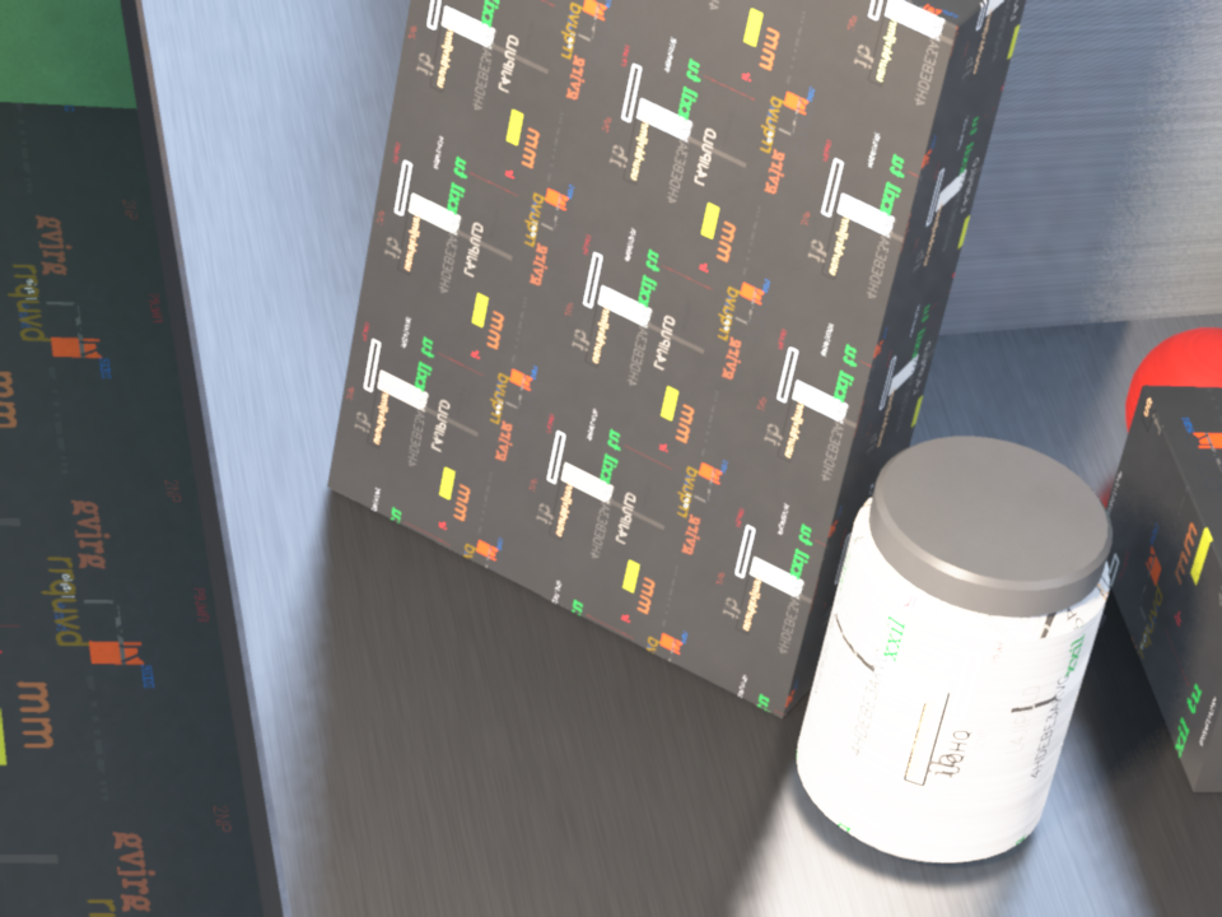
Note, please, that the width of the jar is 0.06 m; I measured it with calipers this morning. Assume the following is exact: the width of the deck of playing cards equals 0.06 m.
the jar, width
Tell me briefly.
Edge to edge, the jar spans 0.06 m.

